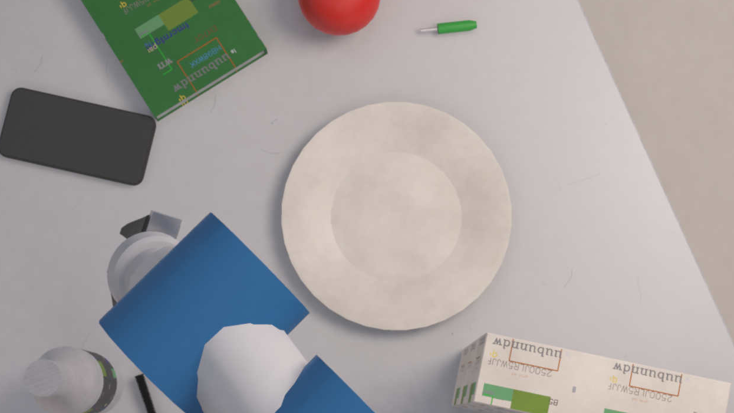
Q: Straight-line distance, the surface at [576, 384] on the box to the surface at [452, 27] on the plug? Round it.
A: Close to 46 cm.
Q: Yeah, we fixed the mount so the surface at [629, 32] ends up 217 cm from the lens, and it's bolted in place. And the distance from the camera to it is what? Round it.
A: The camera is 217 cm from the surface at [629, 32].
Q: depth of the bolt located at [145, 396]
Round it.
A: It's 145 cm away.
